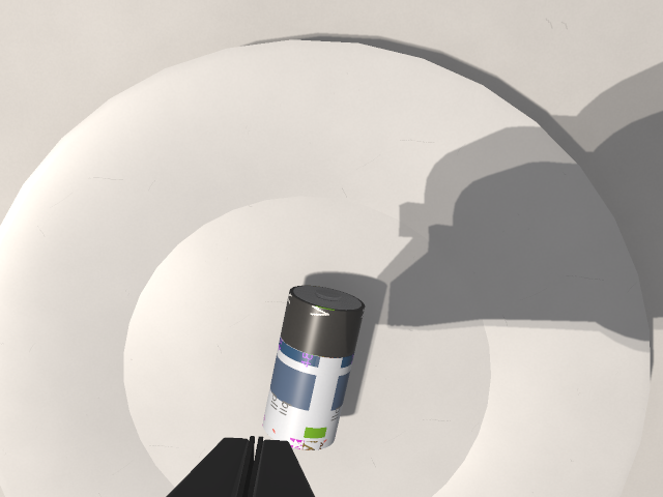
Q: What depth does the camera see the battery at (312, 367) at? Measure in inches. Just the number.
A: 7.7
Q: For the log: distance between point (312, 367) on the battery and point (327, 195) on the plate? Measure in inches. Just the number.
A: 2.3
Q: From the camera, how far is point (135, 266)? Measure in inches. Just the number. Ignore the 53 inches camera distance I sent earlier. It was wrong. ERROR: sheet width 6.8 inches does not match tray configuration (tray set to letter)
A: 8.4
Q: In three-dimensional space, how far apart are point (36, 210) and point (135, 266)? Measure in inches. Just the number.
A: 1.5
